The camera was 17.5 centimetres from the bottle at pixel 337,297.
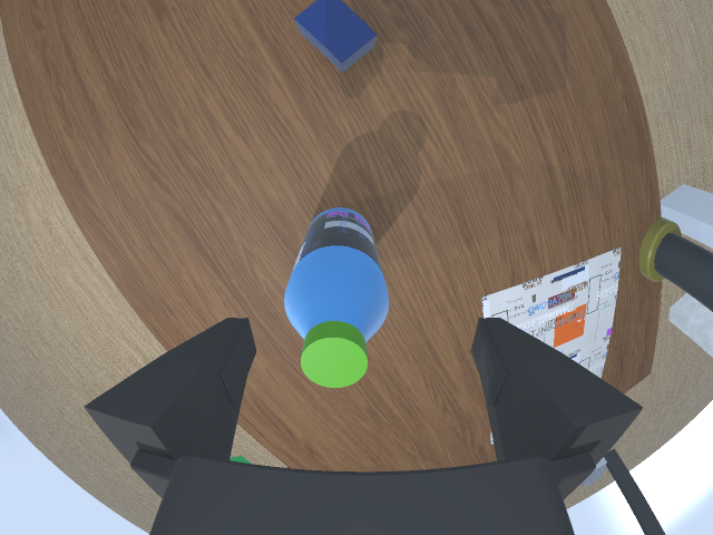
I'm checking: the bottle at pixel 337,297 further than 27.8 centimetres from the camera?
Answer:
No
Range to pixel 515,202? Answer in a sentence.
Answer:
It's 31.9 centimetres away.
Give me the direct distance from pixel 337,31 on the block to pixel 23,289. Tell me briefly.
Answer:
245.8 centimetres
